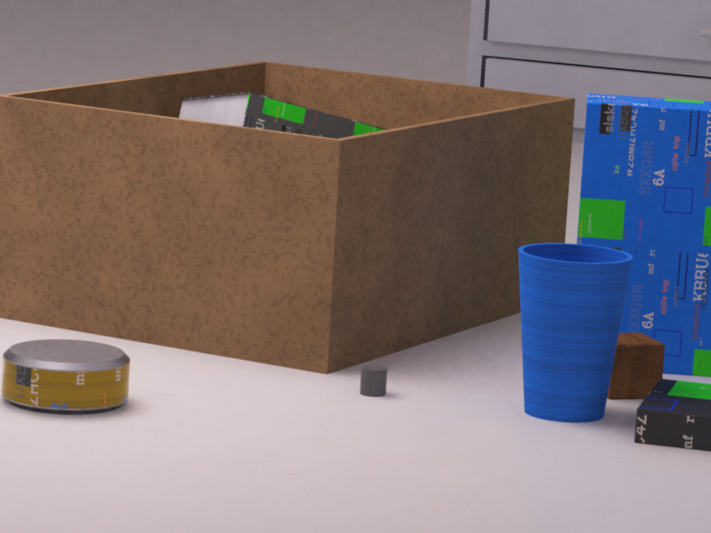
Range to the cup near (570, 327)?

approximately 2.01 m

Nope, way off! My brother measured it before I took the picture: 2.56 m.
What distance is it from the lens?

2.56 m

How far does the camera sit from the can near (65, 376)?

approximately 2.49 m

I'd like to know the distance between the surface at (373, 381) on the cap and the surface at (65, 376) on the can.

approximately 0.3 m

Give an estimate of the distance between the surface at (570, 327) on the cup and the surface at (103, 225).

approximately 0.51 m

